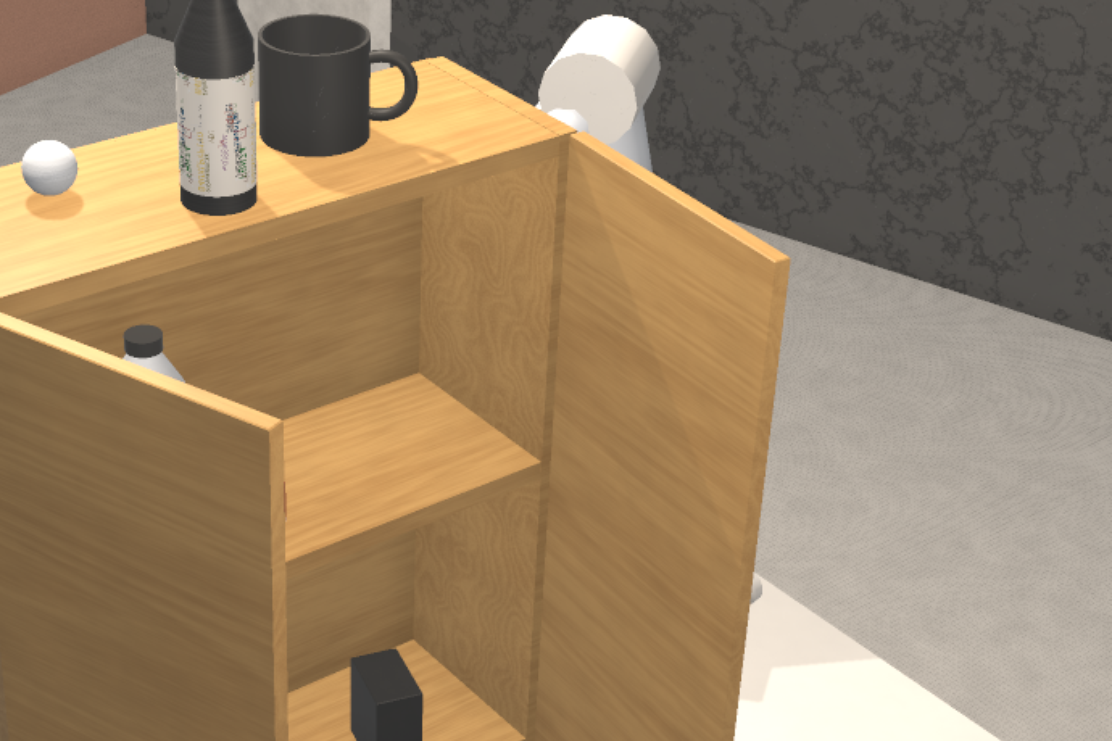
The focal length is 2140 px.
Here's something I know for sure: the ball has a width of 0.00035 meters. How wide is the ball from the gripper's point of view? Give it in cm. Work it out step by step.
0.00035 meters can't be right, so I'll go by the picture.
Depth ≈ 152.3 cm
Endpoints: (30, 186), (68, 149)
Size in the image = √((68 - 30)² + (186 - 149)²) = 53 px
Actual size = depth · size in the image / focal length = 152.3 · 53 / 2140 = 3.8 cm
